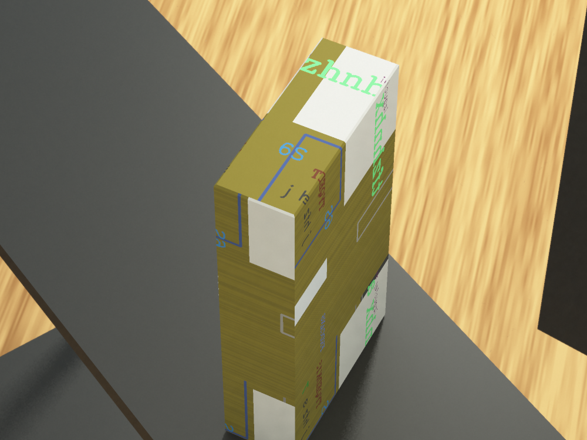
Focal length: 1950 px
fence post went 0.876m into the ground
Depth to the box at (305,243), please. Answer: 0.774m
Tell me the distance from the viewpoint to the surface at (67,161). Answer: 0.996m
